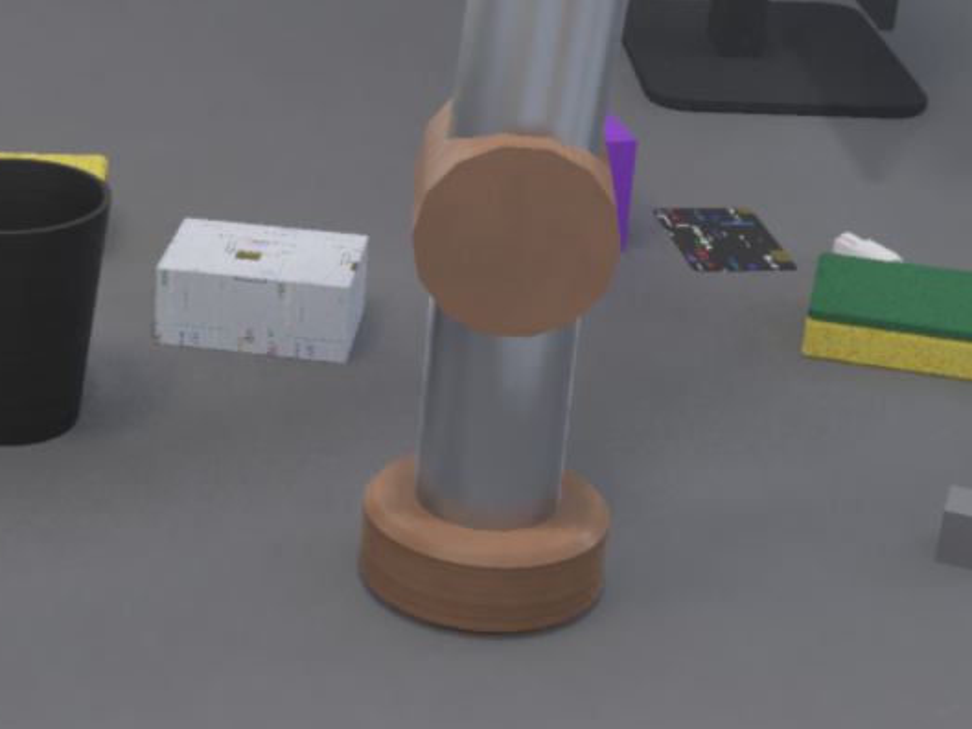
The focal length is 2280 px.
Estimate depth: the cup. Roughly 92.4 cm.
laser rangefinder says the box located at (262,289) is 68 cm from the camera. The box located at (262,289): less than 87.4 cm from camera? Yes.
